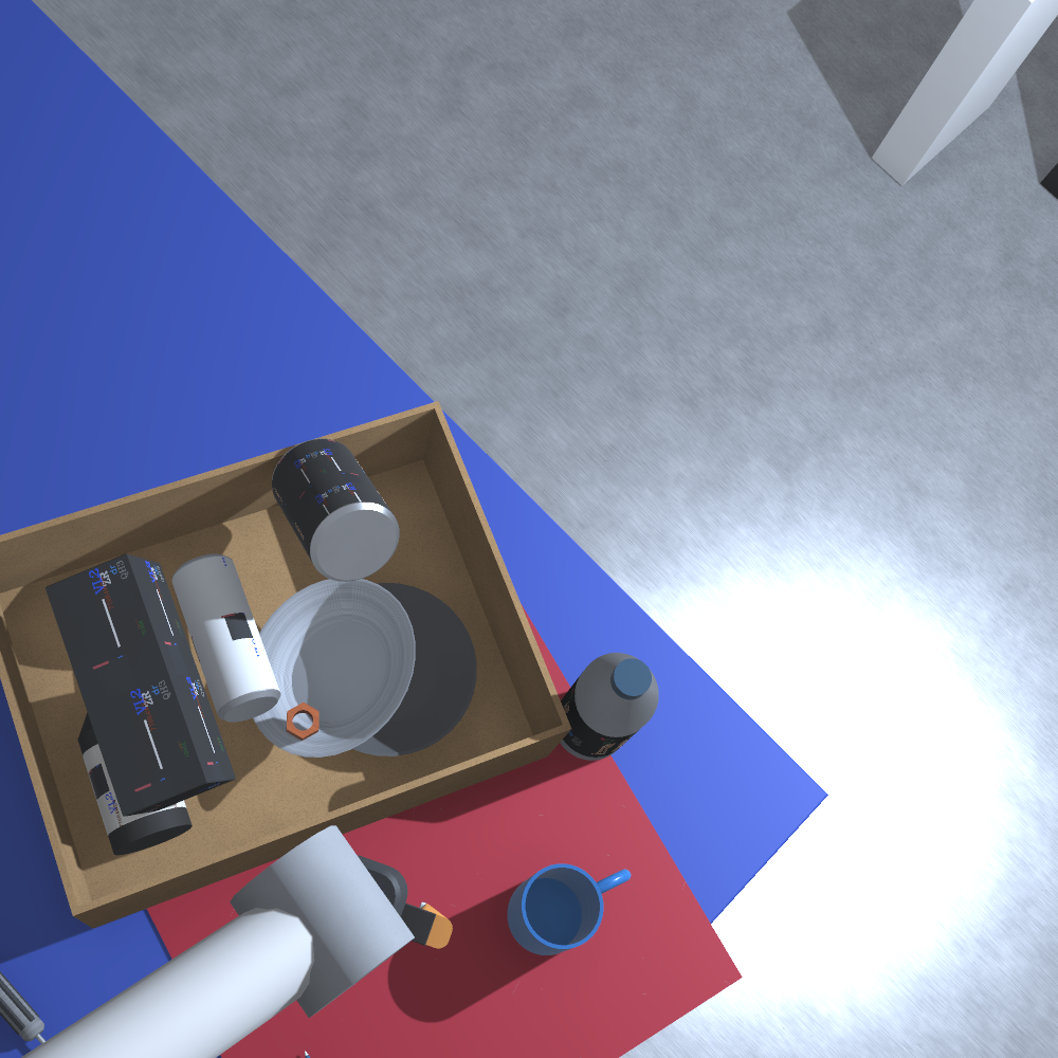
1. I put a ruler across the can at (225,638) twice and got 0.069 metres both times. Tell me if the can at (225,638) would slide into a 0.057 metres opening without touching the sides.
No
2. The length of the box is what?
0.253 metres
